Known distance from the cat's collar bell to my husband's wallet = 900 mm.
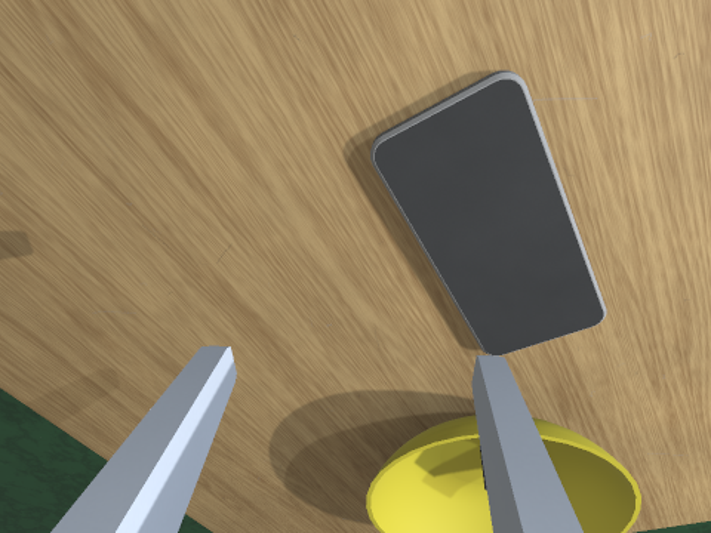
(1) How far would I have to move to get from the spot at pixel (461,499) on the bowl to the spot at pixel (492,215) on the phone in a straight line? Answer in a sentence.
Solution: The segment joining the spot at pixel (461,499) on the bowl and the spot at pixel (492,215) on the phone has a length of 249 mm.
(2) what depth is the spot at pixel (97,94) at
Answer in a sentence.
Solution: The camera is separated from the spot at pixel (97,94) by 194 mm.
